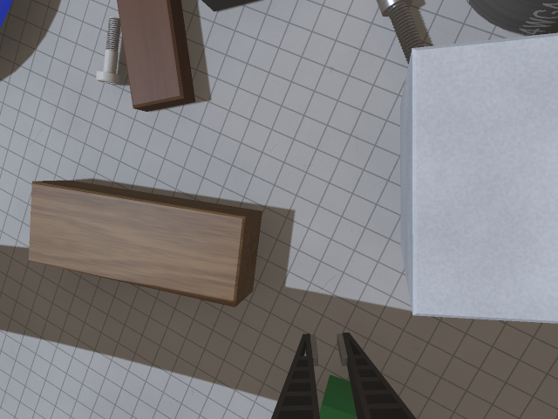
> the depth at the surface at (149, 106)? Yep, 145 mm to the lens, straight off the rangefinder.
Using the given value, 145 mm.
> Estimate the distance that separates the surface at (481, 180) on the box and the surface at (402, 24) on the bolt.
Straight line: 75 mm.
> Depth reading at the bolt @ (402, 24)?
That's 121 mm.
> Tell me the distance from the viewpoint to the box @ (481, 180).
The depth is 66 mm.
